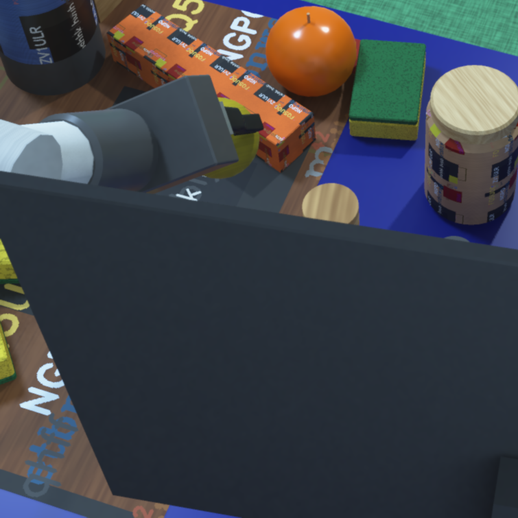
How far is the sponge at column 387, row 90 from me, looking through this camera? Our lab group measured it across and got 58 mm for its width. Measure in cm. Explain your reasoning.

Real size ≈ 5.8 cm, as given
Edge pixels: (353, 85), (421, 93)
Size in the image = √((421 − 353)² + (93 − 85)²) = 68 px
Focal length ≈ 1320 px
Distance = focal length × real size ÷ size in the image = 1320 × 5.8 ÷ 68 = 112.6 cm
